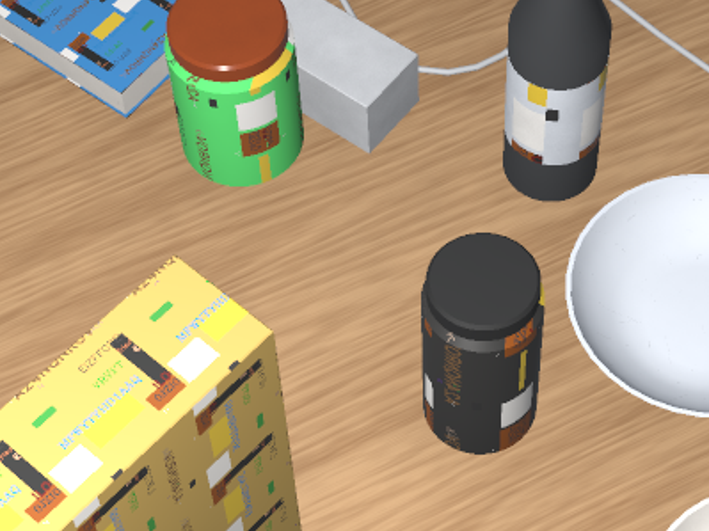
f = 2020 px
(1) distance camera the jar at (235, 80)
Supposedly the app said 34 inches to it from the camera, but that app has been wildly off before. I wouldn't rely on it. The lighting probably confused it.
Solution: Looks like 46.8 inches.
